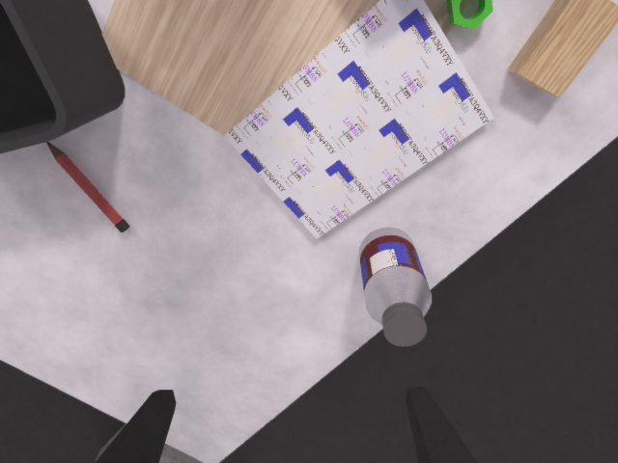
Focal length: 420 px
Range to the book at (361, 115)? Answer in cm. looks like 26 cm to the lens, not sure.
~32.2 cm.
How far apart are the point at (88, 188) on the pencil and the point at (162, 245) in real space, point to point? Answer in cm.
~8.1 cm.
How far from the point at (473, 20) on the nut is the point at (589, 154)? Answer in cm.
~15.2 cm.
